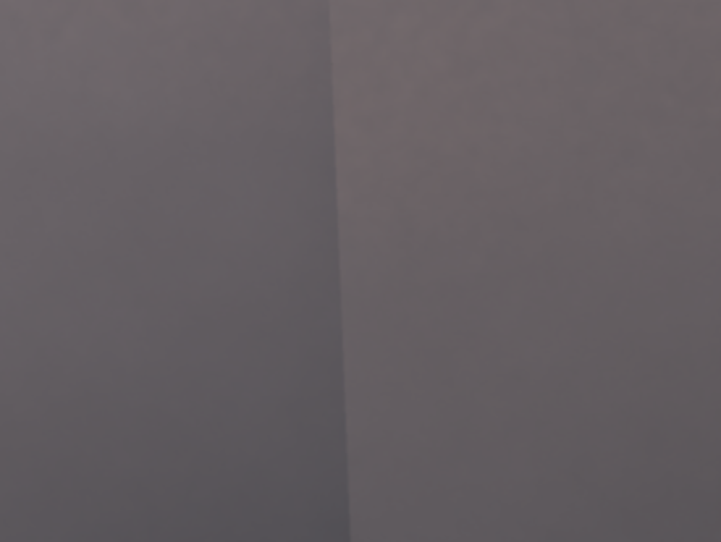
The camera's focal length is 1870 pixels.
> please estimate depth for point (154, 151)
About 263 mm.
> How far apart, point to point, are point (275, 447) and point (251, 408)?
Somewhere around 11 mm.
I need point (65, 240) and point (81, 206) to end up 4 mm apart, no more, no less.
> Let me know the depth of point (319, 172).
262 mm or so.
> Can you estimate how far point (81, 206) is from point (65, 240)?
Estimated: 9 mm.
